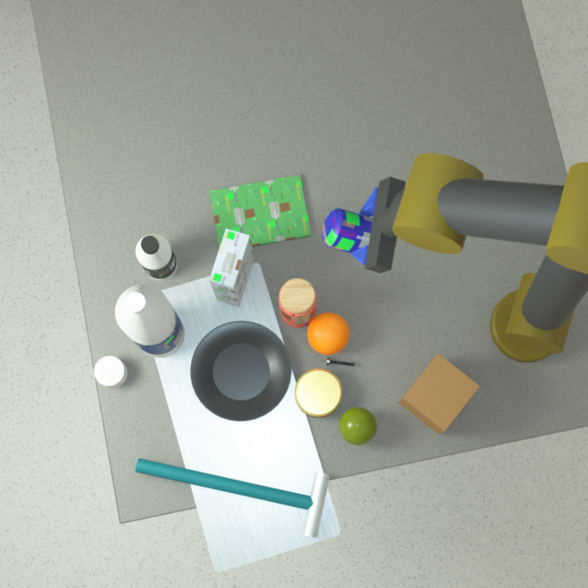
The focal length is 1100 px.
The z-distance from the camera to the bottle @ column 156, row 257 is 6.2 ft.
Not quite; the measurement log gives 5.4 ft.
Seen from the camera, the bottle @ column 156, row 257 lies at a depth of 5.4 ft.
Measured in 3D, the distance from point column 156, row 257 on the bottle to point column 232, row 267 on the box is 0.4 ft.
